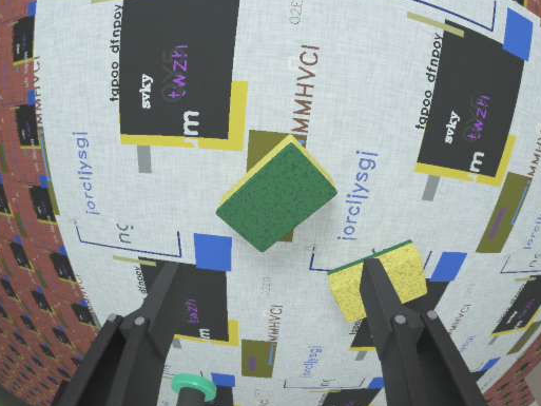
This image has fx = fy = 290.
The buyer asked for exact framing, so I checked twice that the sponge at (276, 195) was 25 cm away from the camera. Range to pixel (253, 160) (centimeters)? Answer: 27.3
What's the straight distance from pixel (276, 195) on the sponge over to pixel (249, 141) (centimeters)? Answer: 5.8
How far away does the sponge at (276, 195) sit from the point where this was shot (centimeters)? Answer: 25
